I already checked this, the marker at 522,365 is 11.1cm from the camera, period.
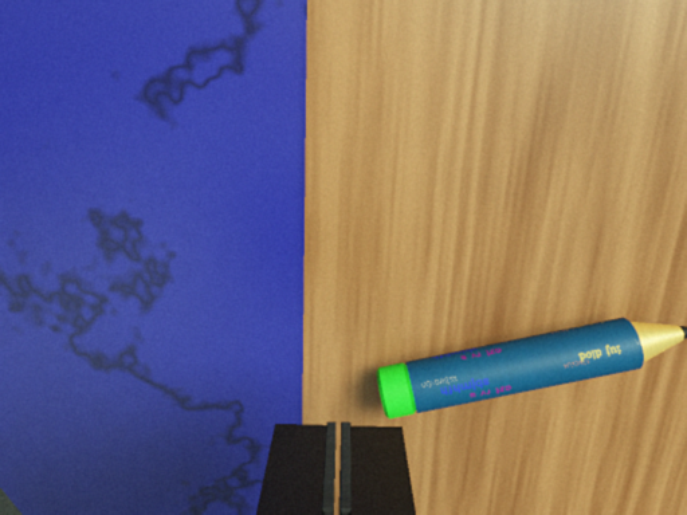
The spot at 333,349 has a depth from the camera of 12.1cm.
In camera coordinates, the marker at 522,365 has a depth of 11.1cm.
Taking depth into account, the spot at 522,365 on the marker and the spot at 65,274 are 9.9cm apart.
